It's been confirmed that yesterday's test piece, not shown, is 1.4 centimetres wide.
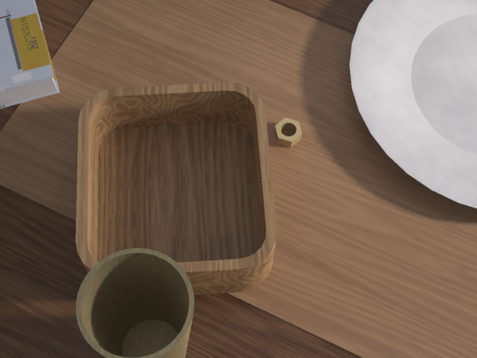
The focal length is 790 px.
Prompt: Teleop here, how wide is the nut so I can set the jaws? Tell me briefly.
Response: Measured across, the nut comes to 2.2 centimetres.

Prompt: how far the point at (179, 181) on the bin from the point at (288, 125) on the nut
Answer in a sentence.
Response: Going straight from the point at (179, 181) on the bin to the point at (288, 125) on the nut covers 9.8 centimetres.

